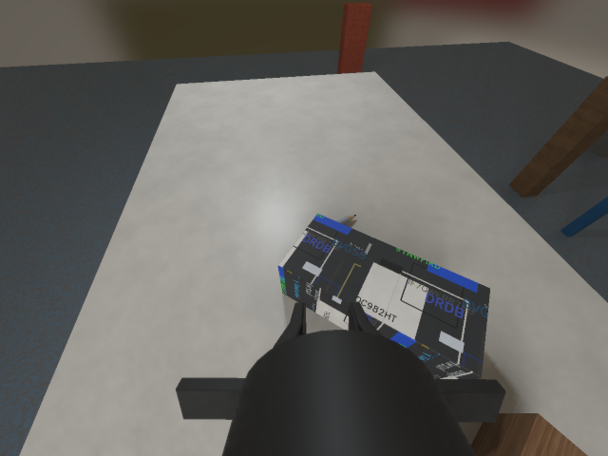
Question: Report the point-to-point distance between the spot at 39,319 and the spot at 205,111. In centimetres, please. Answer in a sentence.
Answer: It's about 140.4 cm.

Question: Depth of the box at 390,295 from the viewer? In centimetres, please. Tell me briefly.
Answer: Somewhere near 22.2 cm.

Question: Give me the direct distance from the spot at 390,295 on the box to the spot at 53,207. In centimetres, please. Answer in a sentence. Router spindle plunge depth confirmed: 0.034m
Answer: I'd say 231.4 cm.

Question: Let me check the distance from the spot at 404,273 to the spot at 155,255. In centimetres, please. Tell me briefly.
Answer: Roughly 32.9 cm.

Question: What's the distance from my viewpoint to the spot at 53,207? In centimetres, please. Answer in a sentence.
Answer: The camera is 162.4 cm from the spot at 53,207.

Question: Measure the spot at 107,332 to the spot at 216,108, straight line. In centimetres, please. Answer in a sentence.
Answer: The distance is about 55.9 cm.

